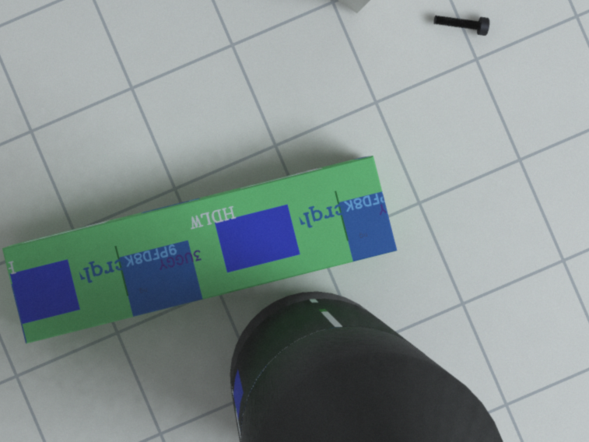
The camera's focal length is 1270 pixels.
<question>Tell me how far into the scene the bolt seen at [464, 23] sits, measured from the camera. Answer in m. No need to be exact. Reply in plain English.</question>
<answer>That's 0.66 m.</answer>
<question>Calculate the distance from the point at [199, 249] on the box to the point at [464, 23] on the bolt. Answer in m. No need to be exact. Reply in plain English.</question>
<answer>It comes to 0.18 m.</answer>
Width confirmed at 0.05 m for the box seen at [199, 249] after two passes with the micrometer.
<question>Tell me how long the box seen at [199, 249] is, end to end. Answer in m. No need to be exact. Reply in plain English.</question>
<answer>0.19 m end to end.</answer>
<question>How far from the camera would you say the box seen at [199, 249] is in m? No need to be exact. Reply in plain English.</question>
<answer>0.65 m.</answer>
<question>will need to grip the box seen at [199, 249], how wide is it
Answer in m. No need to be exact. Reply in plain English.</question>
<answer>0.05 m, going by the figure you gave.</answer>
